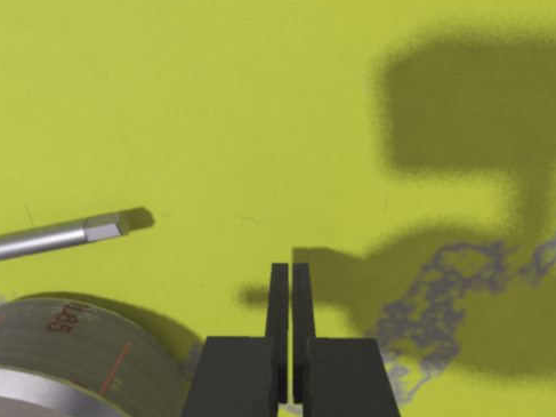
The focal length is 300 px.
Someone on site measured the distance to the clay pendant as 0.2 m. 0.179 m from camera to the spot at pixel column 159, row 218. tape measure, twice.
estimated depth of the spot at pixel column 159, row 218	0.179 m.
